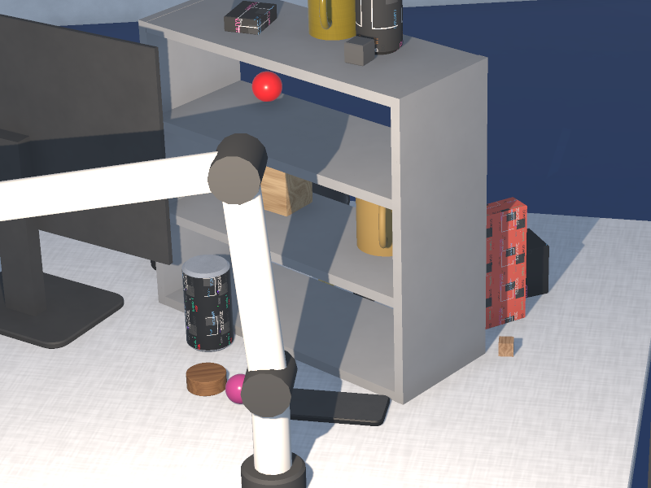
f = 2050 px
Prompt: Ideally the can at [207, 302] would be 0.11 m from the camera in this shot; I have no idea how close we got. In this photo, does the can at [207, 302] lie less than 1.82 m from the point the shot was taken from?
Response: no

